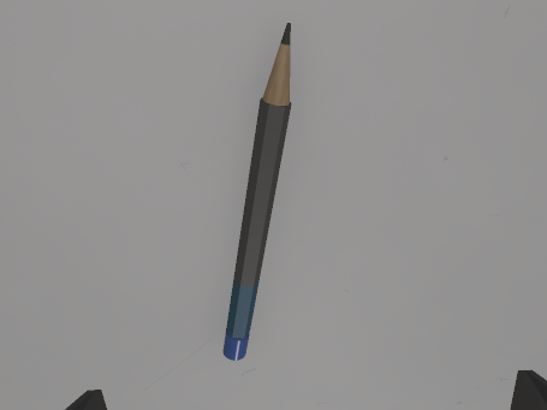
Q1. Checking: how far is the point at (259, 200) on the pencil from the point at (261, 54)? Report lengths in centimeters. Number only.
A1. 4.6

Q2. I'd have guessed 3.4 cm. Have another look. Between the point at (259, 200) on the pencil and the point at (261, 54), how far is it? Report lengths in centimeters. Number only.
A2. 4.6

